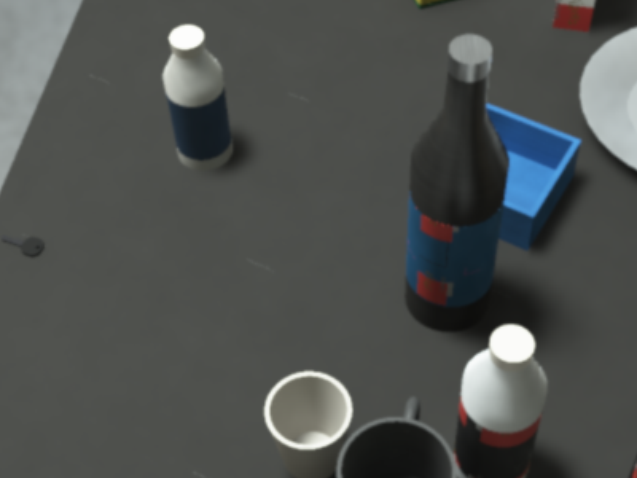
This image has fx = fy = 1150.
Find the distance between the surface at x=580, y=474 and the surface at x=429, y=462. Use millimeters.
131
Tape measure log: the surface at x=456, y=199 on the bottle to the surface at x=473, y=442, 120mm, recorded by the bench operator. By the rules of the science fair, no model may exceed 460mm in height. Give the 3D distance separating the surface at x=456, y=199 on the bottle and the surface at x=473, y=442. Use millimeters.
120
